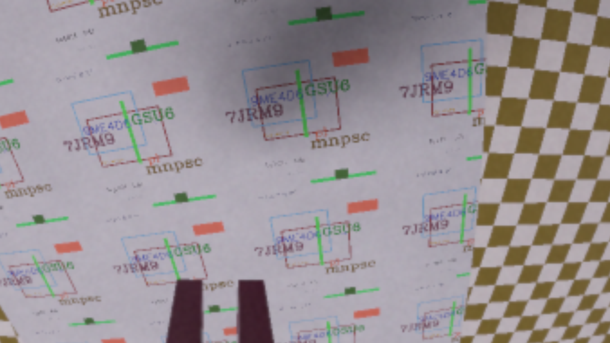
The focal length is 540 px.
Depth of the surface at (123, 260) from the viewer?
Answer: 0.201 meters
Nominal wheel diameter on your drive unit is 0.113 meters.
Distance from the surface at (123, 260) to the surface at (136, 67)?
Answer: 0.082 meters
